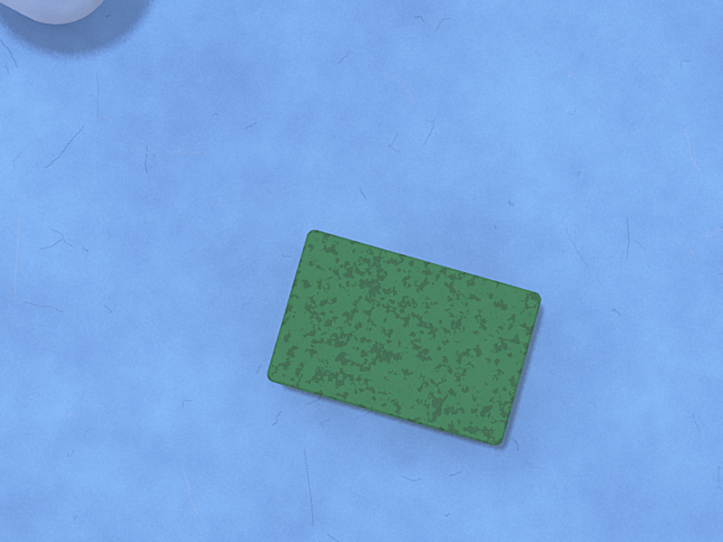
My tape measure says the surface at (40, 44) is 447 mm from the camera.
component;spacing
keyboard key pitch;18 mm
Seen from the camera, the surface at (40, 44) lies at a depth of 447 mm.
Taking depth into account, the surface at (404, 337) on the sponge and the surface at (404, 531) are 75 mm apart.
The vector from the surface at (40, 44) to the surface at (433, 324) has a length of 179 mm.
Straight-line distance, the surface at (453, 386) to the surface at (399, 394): 18 mm.
